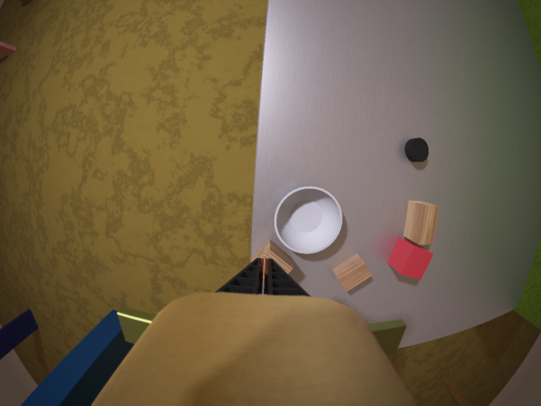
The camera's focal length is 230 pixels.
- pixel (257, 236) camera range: 333 mm
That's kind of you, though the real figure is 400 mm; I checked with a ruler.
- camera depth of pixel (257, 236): 400 mm
